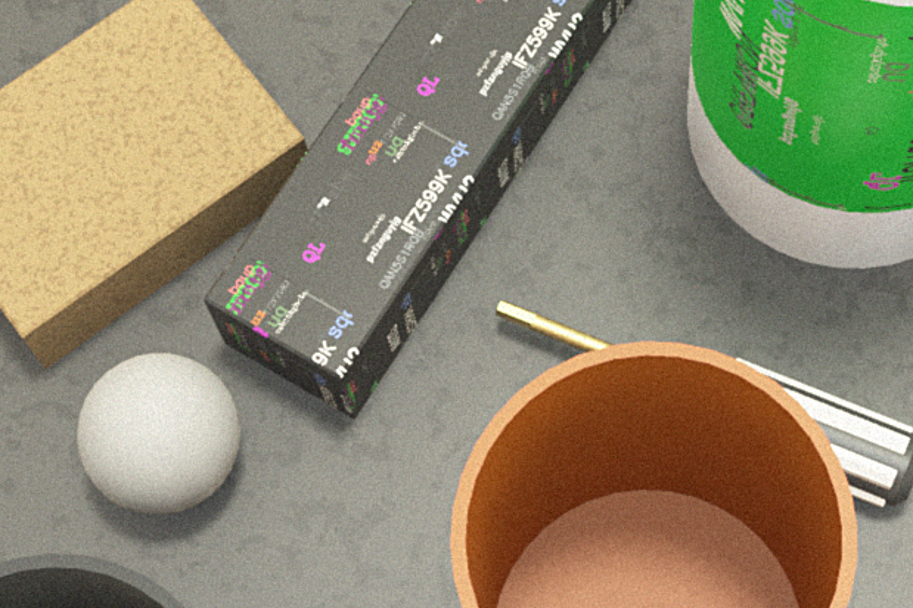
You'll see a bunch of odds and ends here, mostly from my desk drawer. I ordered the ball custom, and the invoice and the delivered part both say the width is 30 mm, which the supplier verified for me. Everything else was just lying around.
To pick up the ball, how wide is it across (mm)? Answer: 30
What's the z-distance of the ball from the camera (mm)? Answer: 439
